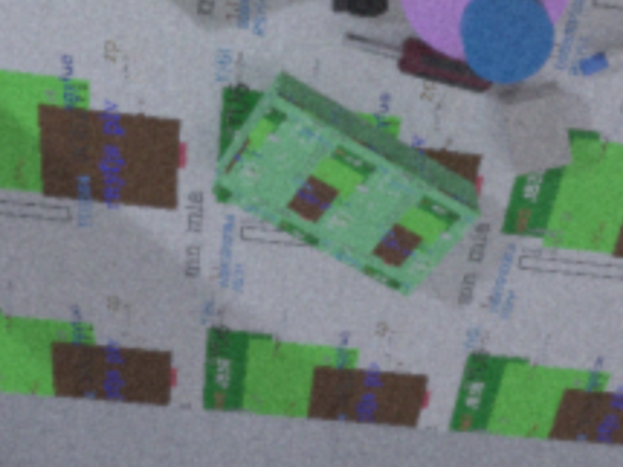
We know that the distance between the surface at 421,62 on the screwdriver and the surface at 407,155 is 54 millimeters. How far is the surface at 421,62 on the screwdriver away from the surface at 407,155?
54 millimeters
